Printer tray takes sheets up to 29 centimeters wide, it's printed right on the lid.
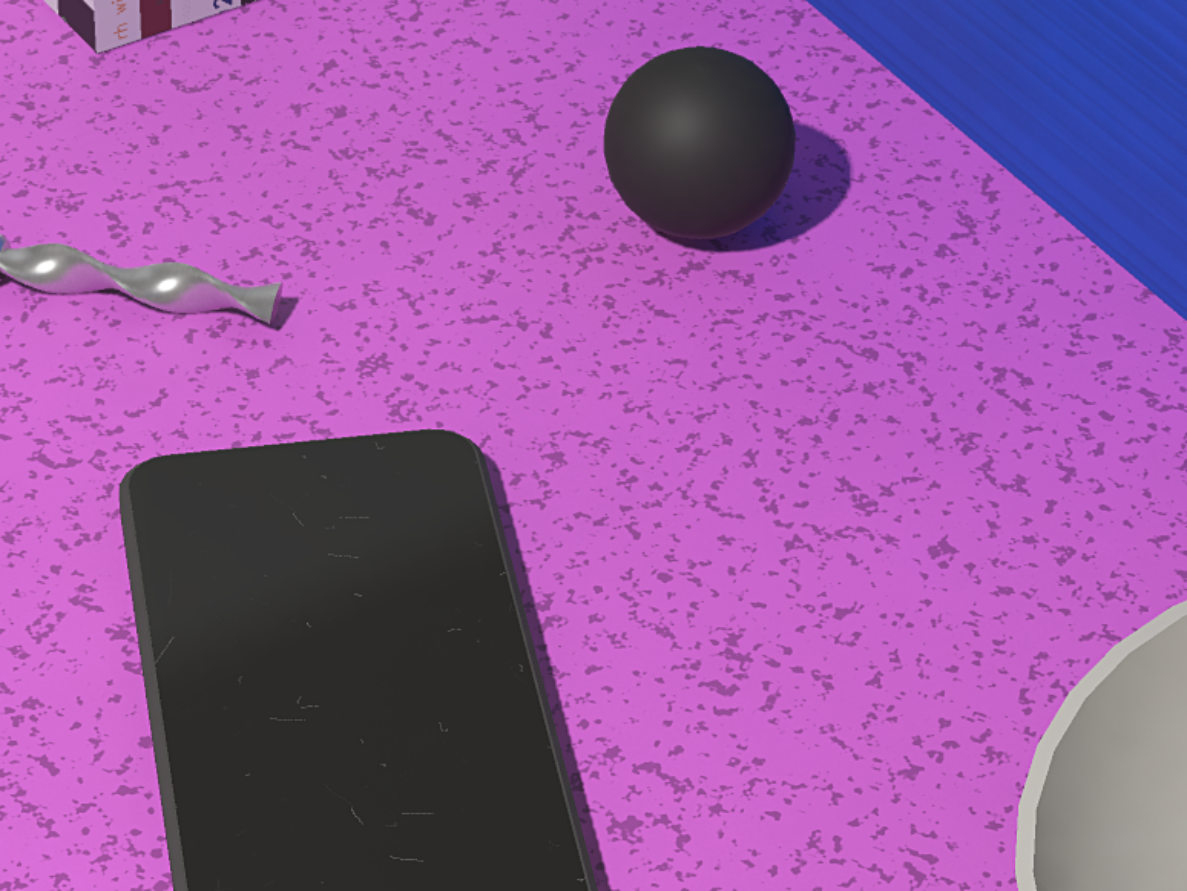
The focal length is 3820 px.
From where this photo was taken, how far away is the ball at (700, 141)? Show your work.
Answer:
True size ~ 4.0 cm
Opposite edges: (605, 142), (795, 142)
Size in the image = 795 - 605 = 190 px
Depth = focal length * true size / size in the image = 3820 * 4.0 / 190 = 80.4 cm
